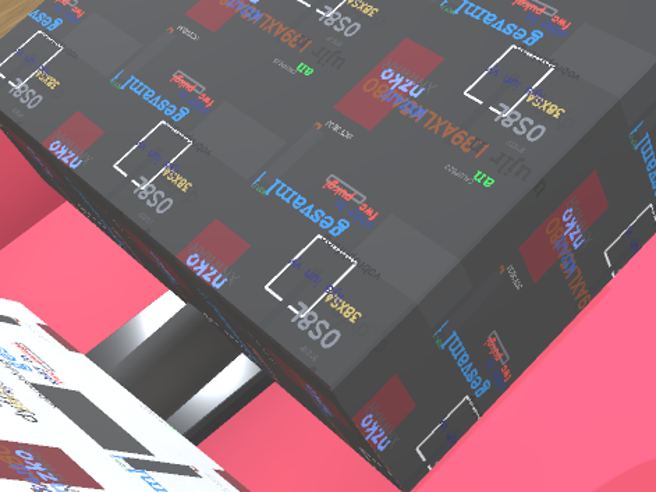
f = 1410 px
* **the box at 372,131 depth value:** 40.9 cm
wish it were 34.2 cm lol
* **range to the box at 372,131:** 40.9 cm
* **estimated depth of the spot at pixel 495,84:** 40.2 cm
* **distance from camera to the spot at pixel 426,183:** 39 cm
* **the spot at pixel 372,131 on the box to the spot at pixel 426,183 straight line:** 2.9 cm
